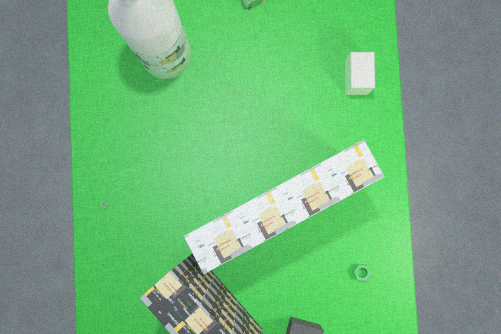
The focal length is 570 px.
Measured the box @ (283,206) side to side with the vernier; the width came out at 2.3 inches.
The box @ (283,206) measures 2.3 inches across.
